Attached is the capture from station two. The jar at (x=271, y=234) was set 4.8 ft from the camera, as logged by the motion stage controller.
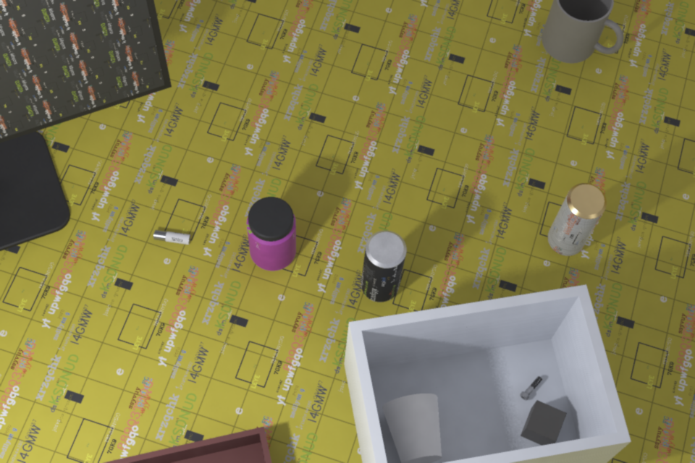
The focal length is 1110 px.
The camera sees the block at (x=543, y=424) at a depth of 4.7 ft.
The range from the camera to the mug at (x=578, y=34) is 5.4 ft.
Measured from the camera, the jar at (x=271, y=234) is 4.8 ft away.
